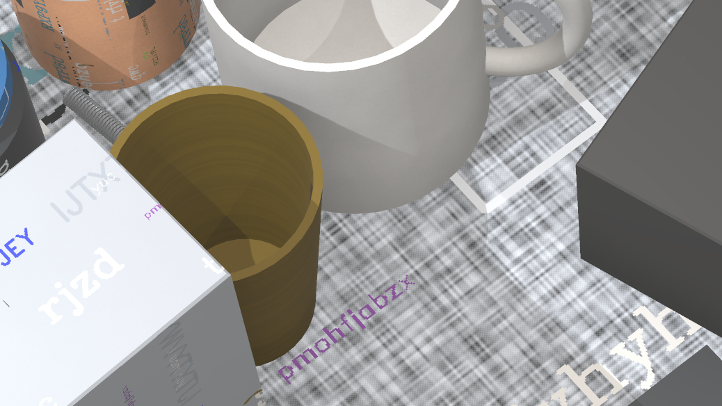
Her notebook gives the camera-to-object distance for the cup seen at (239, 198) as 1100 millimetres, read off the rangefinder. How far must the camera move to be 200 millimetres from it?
900 millimetres
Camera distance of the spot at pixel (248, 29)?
1144 millimetres
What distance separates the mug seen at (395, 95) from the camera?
1059 millimetres
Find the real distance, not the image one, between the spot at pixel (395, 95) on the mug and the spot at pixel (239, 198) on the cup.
73 millimetres
